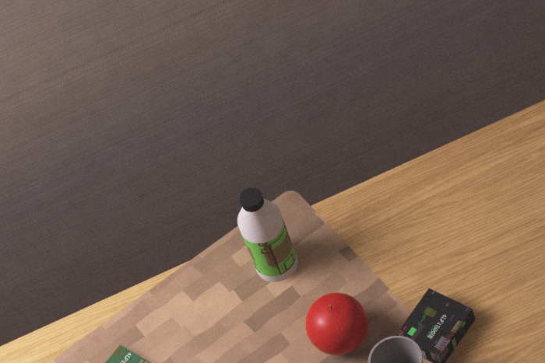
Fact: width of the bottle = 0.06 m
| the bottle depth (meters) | 3.13 |
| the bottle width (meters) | 0.06 |
